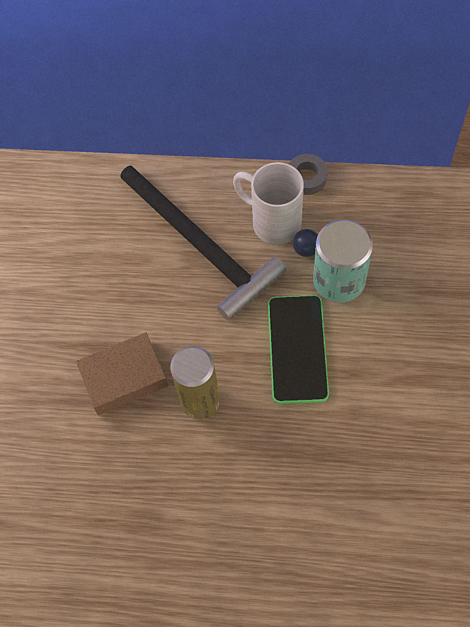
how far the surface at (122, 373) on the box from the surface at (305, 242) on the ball 313 mm.
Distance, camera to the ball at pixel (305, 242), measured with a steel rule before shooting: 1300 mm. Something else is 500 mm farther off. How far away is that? 1800 mm.
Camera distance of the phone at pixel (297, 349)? 1264 mm.
